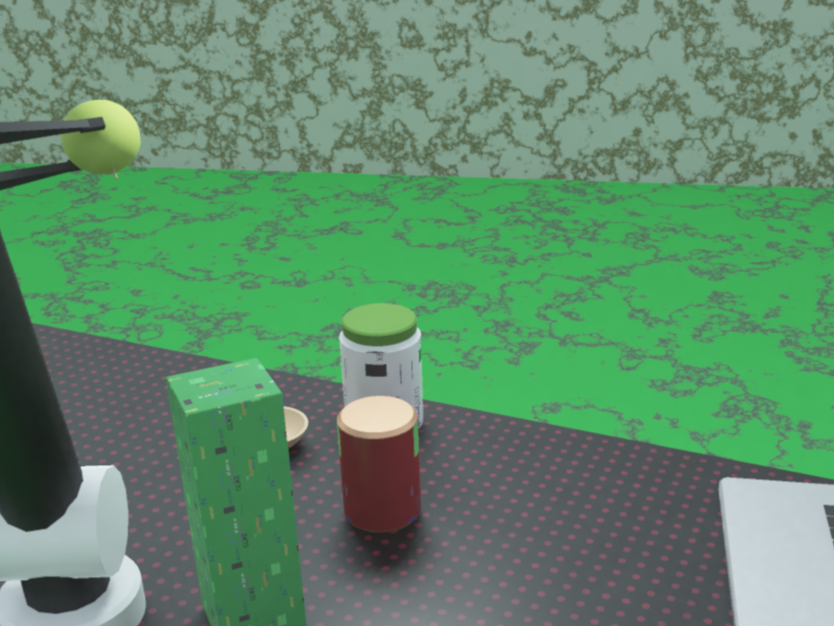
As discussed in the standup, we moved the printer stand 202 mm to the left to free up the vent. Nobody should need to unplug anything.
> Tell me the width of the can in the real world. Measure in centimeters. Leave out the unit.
7.2
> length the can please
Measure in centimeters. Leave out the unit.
12.6
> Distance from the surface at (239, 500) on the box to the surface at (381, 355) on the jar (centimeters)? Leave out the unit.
31.9
